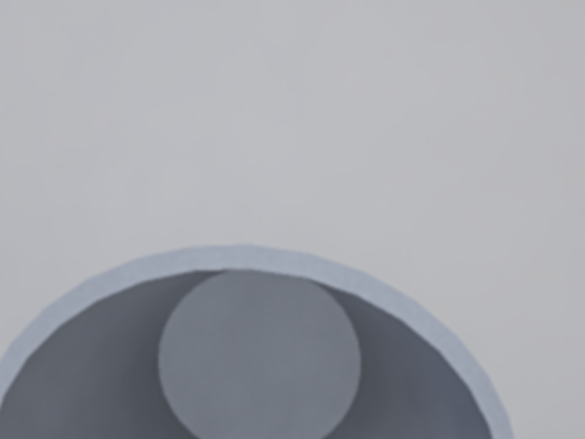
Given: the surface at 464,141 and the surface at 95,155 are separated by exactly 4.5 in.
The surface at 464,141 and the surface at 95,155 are 4.5 in apart.
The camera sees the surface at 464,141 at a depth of 7.4 in.
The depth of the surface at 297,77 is 7.3 in.
